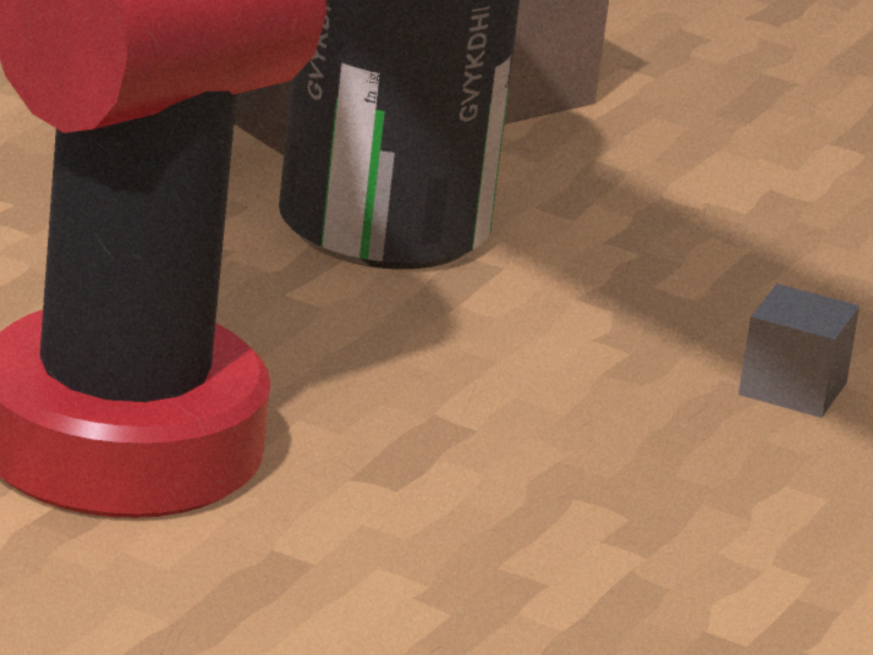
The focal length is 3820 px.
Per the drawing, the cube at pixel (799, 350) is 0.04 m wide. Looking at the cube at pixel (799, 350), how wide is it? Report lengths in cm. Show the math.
Physical size ~ 4.0 cm (given)
No estimate is needed, so the answer is 4.0 cm.
